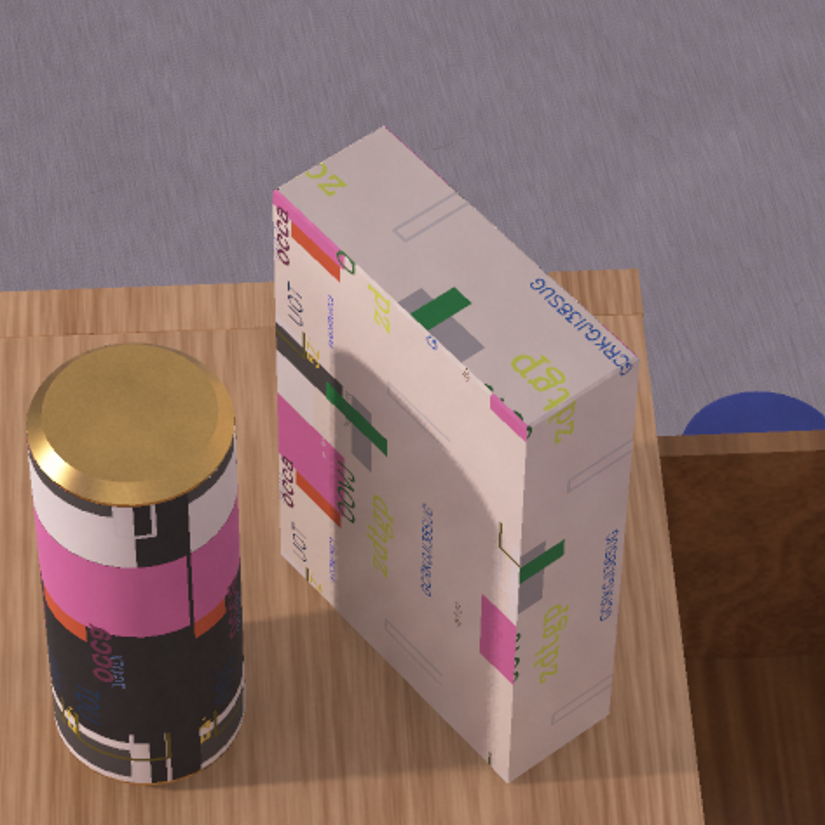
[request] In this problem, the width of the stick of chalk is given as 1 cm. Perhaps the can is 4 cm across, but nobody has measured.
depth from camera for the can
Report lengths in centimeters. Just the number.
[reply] 103.3
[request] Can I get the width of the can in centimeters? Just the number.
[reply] 5.2
